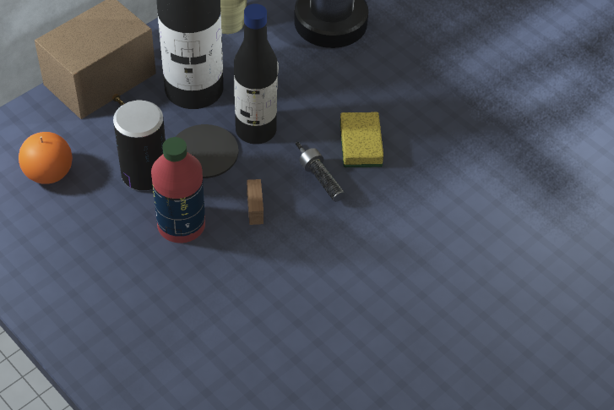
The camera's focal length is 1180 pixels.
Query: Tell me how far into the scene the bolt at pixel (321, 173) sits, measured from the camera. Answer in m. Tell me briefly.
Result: Around 1.65 metres.
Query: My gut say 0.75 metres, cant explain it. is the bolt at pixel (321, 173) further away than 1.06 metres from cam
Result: yes
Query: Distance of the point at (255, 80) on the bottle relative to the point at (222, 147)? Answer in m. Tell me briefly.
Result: 0.14 metres
